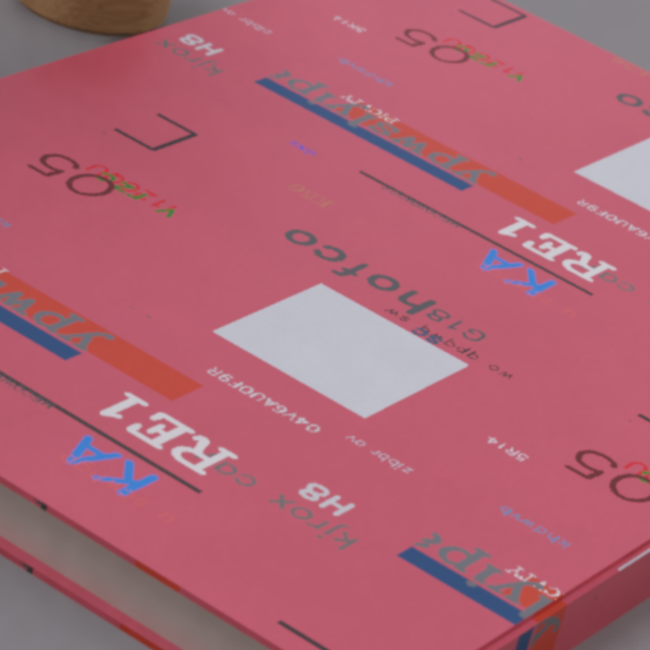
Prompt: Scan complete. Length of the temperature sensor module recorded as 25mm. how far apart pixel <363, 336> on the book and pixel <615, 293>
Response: 50mm.

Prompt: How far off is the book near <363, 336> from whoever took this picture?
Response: 462mm.

